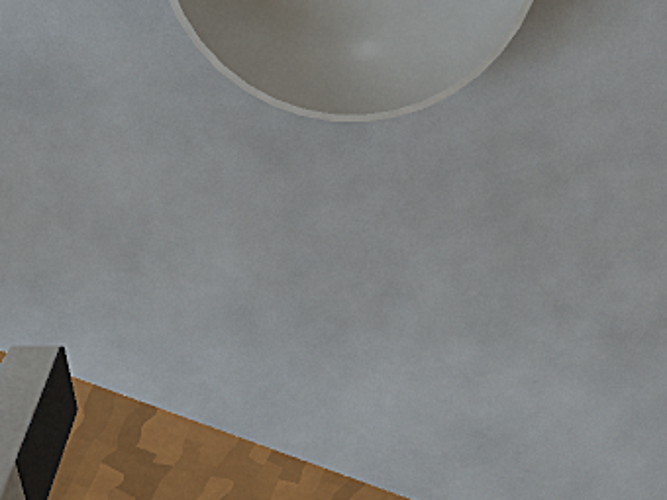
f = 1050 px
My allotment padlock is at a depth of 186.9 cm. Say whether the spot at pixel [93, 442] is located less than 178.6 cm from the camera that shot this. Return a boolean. True
